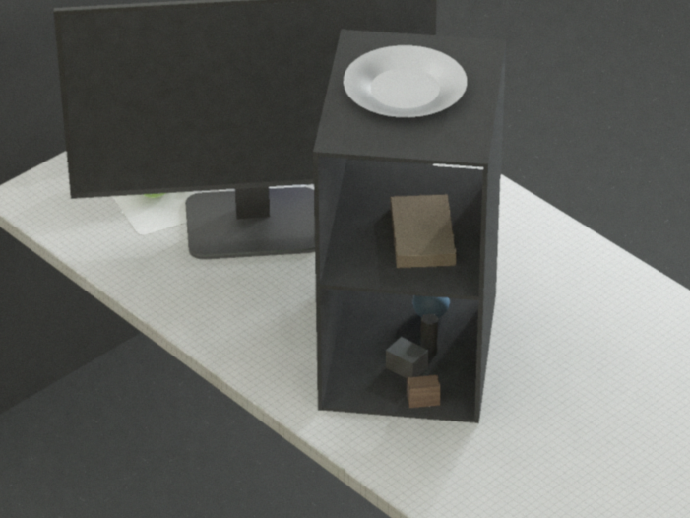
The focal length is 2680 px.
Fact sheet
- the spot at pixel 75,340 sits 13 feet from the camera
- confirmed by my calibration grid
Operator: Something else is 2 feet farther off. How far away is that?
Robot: That comes to 15 feet.
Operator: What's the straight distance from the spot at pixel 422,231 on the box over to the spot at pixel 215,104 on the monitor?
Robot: It comes to 1.2 feet.
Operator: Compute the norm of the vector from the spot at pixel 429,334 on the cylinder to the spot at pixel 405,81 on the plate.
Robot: I get 1.1 feet.
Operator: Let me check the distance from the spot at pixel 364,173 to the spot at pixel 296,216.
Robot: I get 0.8 feet.
